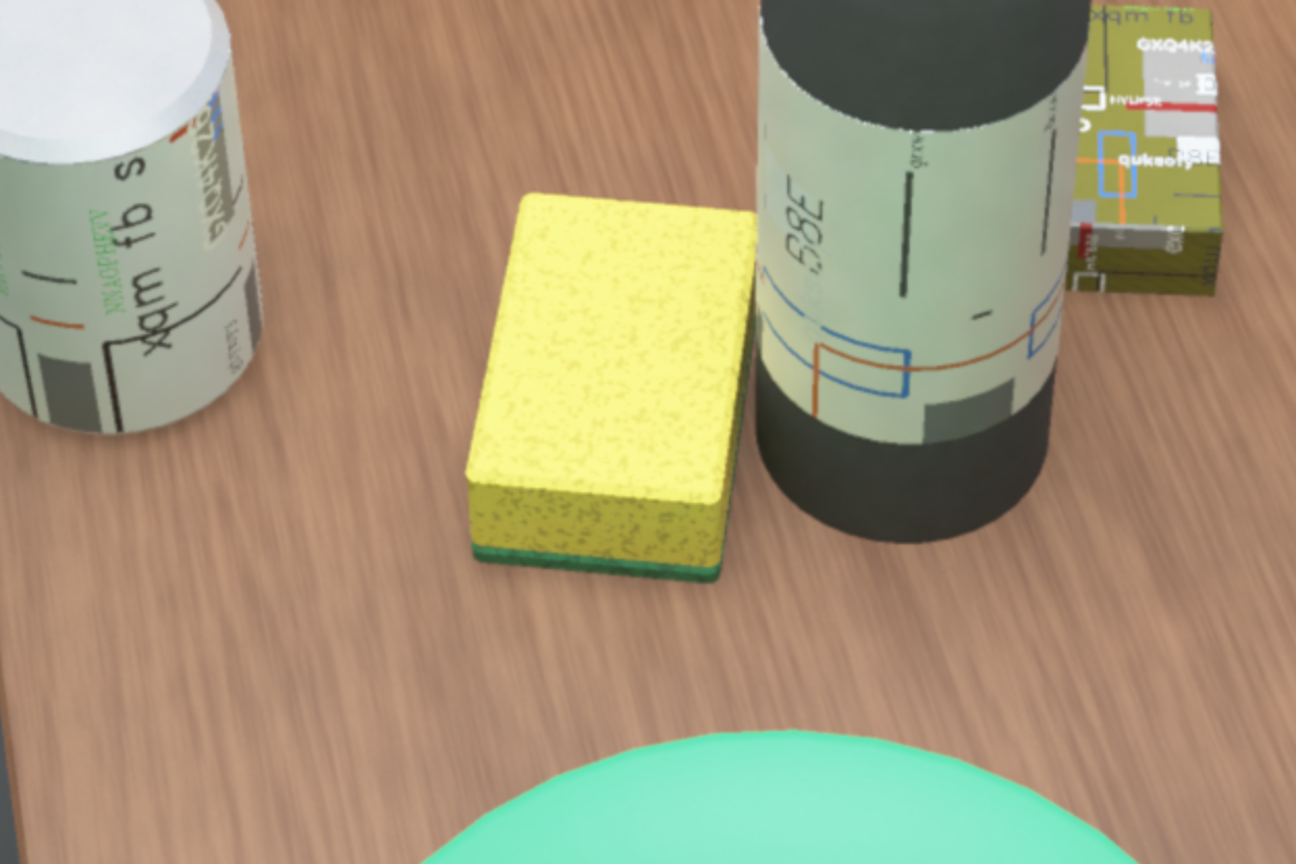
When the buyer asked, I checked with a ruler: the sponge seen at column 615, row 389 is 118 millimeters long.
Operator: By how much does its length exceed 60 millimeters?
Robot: 58 millimeters
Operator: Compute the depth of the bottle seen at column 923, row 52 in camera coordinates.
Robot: about 1027 millimeters
